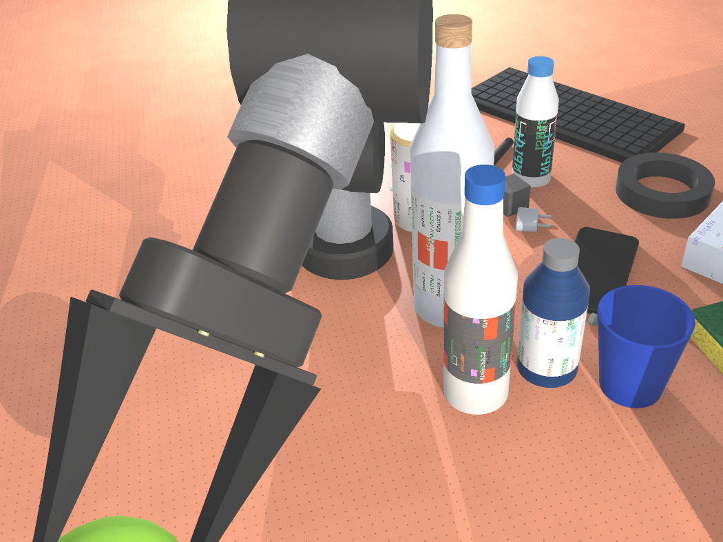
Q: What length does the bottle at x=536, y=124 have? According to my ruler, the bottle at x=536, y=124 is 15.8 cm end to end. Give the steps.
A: Physical size = 15.8 cm, as given
Answer: 15.8 cm
